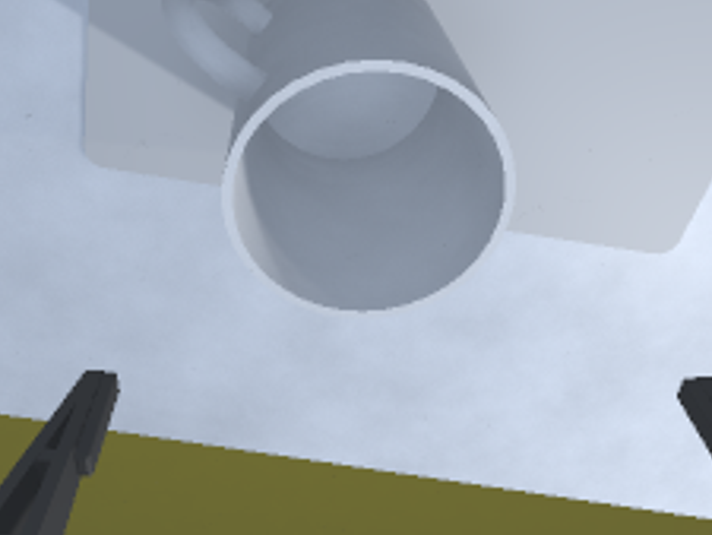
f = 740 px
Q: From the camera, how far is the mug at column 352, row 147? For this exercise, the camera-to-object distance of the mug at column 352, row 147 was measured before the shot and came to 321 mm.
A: 321 mm.
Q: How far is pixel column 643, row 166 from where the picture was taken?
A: 342 mm.
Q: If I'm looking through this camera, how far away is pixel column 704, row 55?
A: 314 mm.
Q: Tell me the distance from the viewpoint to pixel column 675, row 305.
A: 392 mm.
